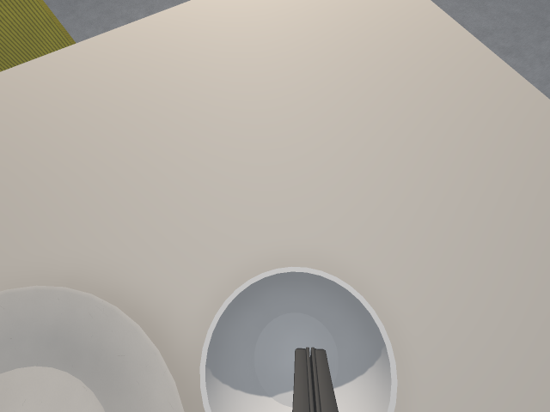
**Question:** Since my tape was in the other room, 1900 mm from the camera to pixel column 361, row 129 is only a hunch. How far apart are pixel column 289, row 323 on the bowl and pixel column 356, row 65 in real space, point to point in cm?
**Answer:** 25.4 centimeters

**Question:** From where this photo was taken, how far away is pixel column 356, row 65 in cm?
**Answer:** 29.1 centimeters

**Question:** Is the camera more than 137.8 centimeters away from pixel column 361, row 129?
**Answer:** Nope

